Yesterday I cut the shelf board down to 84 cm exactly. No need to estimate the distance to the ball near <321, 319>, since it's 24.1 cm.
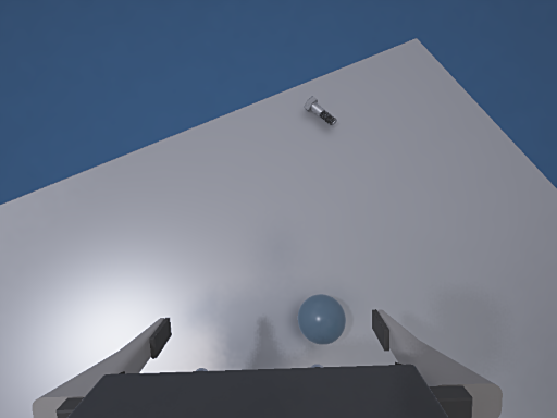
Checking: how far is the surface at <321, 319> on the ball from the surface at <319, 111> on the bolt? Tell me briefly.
22.4 cm

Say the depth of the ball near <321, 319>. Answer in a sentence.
The camera is 24.1 cm from the ball near <321, 319>.

